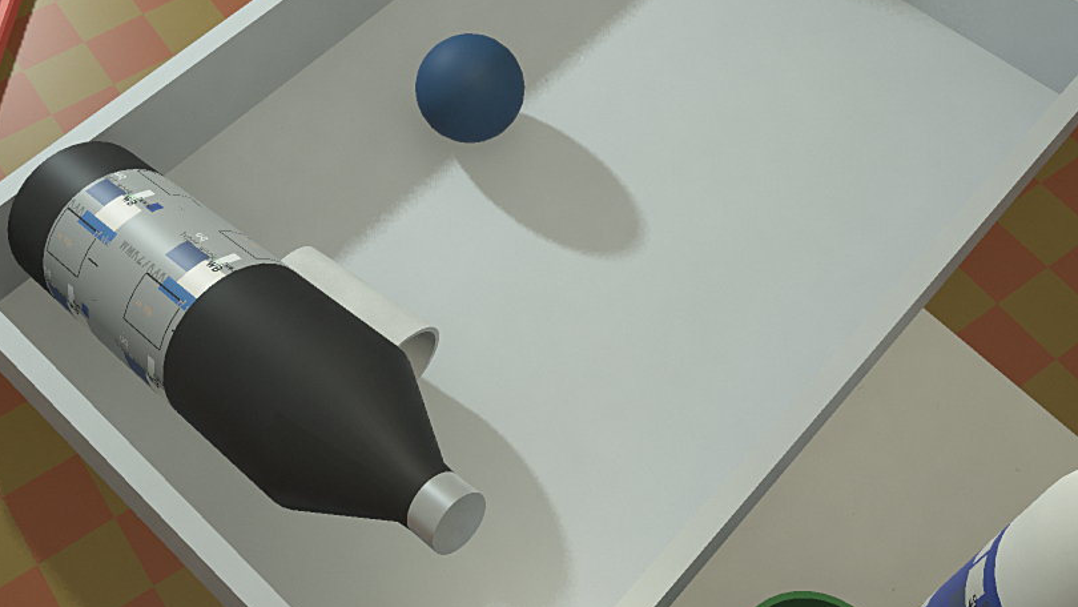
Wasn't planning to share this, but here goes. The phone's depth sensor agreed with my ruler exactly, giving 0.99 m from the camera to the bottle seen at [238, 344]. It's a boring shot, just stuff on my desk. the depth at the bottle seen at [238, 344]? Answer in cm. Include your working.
Depth: about 99.0 cm (from the question)
No estimate is needed, so the answer is 99.0 cm.
